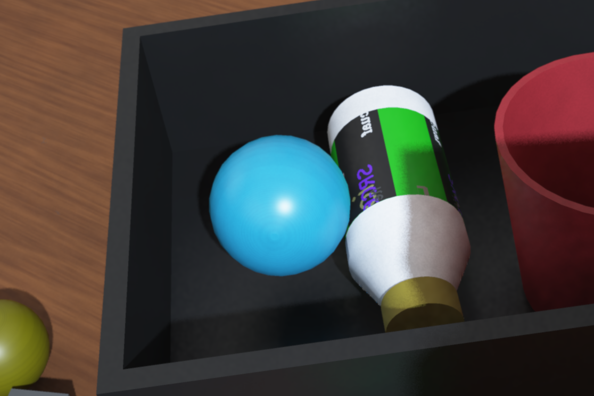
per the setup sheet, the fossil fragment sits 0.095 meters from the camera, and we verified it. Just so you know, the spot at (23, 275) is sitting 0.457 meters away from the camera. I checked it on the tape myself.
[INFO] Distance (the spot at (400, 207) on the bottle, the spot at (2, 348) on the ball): 0.163 meters
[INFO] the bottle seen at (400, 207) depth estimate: 0.387 meters
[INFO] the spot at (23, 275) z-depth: 0.457 meters
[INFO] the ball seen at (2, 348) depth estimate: 0.384 meters
